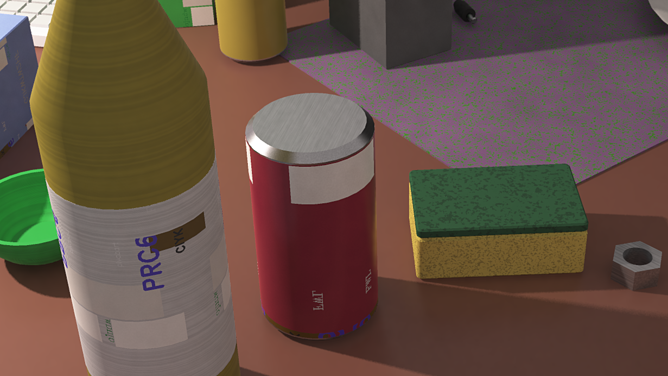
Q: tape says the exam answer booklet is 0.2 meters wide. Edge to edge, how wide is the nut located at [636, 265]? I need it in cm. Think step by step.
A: Depth ≈ 65.8 cm
Edges: (612, 262), (659, 269)
Apparent span = √((659 − 612)² + (269 − 262)²) = 48 px
Focal length ≈ 1170 px
Real span = depth × apparent span / focal length = 65.8 × 48 / 1170 = 2.7 cm
